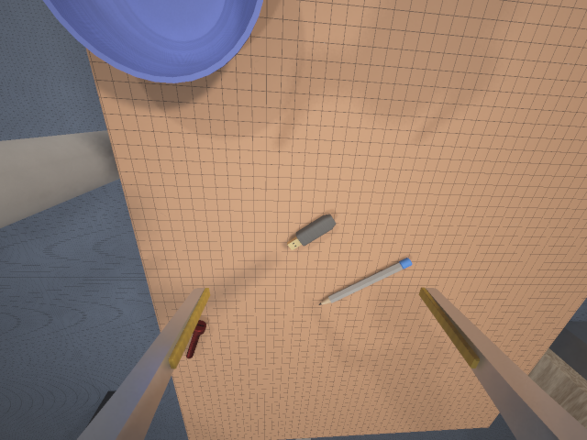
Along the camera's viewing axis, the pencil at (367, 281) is 25 centimeters out.
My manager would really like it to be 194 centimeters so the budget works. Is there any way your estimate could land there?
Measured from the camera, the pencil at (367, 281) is 25 centimeters away.
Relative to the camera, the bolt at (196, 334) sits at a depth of 25 centimeters.
